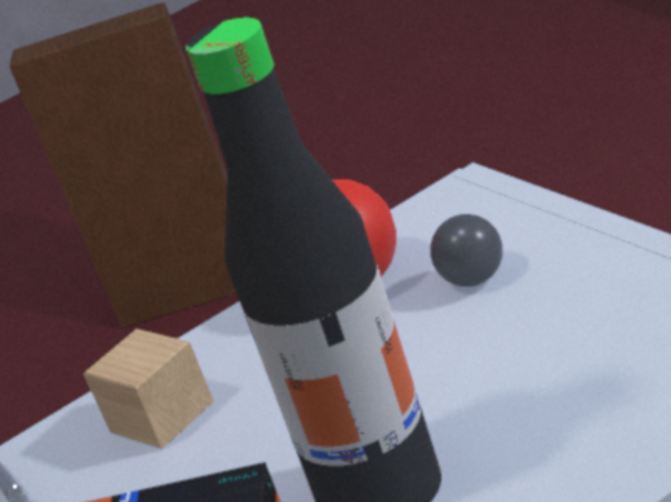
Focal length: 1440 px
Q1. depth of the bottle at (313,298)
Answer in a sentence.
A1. Along the camera's viewing axis, the bottle at (313,298) is 0.581 m out.

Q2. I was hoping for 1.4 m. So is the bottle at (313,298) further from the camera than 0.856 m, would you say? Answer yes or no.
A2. no

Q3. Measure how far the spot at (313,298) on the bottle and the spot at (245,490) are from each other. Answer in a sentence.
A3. In the real scene, the spot at (313,298) on the bottle and the spot at (245,490) are separated by 0.081 m, point to point.

